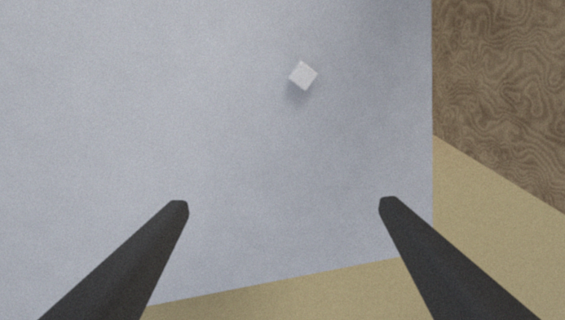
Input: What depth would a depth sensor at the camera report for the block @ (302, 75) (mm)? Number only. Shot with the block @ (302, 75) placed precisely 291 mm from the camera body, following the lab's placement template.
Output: 291
